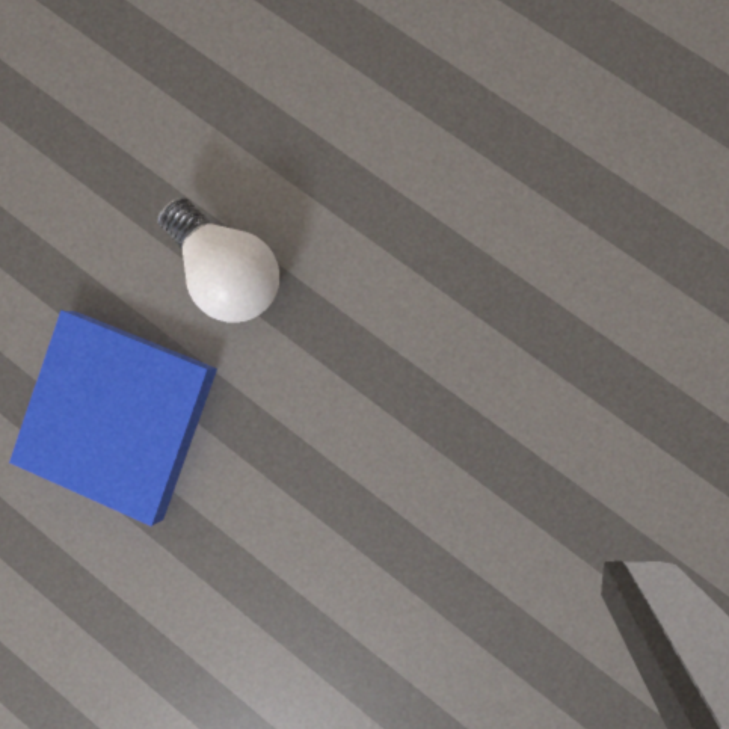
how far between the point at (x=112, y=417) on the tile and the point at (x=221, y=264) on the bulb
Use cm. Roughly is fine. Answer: 6 cm
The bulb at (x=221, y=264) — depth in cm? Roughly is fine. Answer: 21 cm
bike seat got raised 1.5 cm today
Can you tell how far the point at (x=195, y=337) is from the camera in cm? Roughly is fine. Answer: 24 cm
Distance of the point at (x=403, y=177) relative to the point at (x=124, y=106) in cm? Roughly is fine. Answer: 9 cm
